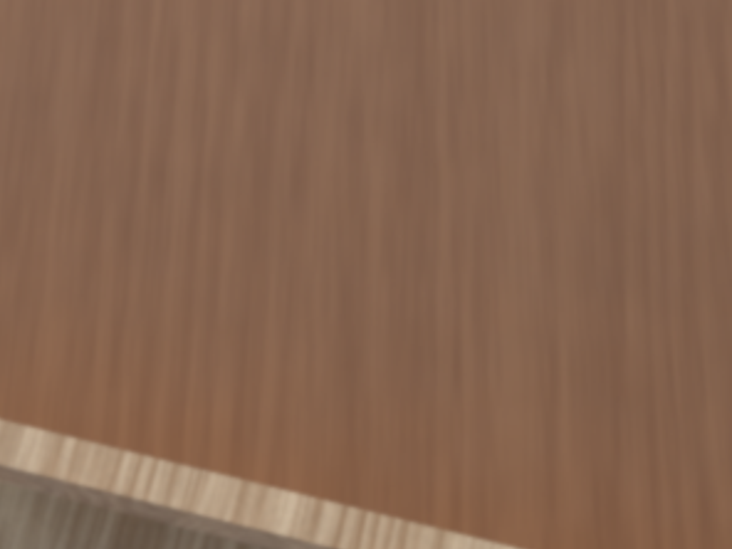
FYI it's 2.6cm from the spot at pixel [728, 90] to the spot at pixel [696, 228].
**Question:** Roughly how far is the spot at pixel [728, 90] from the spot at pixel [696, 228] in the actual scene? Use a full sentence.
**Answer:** Measured in 3D, the distance from the spot at pixel [728, 90] to the spot at pixel [696, 228] is 2.6cm.

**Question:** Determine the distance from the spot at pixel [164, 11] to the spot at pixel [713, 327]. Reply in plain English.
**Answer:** Straight-line distance, the spot at pixel [164, 11] to the spot at pixel [713, 327]: 10.3cm.

